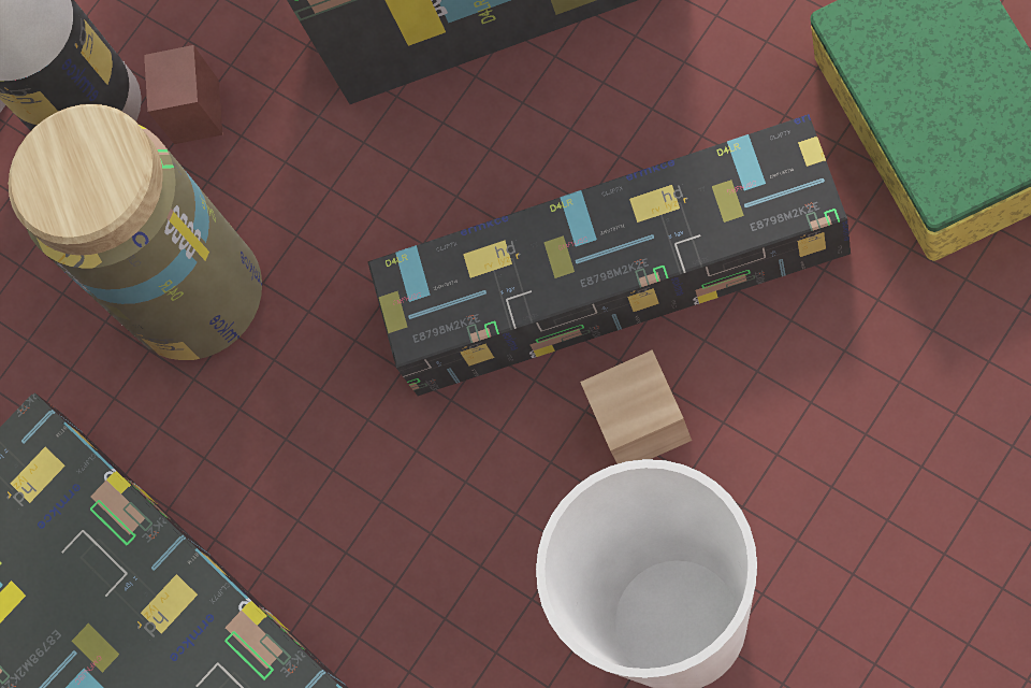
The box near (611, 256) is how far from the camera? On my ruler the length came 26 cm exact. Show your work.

Actual span = 26.0 cm, as given
Endpoints: (386, 331), (833, 182)
Span in the image = √((833 − 386)² + (331 − 182)²) = 471 px
Focal length ≈ 2070 px
Depth = focal length × actual span ÷ span in the image = 2070 × 26.0 ÷ 471 = 114.3 cm
